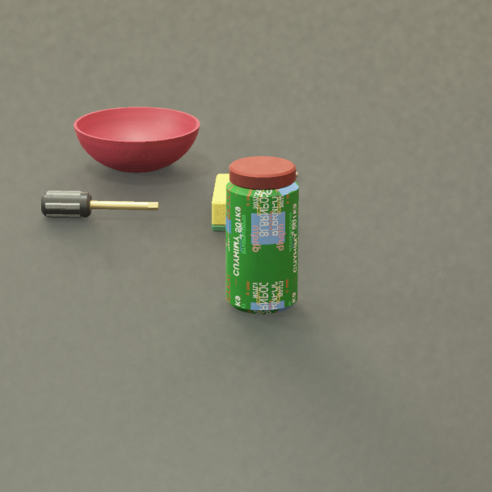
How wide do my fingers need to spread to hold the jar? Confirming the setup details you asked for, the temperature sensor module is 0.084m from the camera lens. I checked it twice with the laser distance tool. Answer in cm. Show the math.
Depth: about 236.3 cm
Edge pixels: (226, 235), (297, 235)
Size in pixels = 297 - 226 = 71 px
Focal length: about 2550 px
True size = depth * size in pixels / focal length = 236.3 * 71 / 2550 = 6.6 cm
